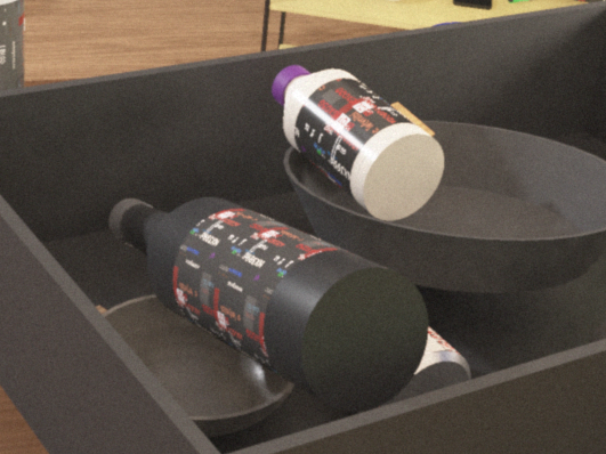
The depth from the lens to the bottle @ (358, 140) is 37 inches.
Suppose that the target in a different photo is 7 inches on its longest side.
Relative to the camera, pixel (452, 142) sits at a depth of 44 inches.
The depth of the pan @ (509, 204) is 42 inches.
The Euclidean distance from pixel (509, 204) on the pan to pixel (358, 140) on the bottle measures 7 inches.
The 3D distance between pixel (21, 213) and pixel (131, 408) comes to 13 inches.
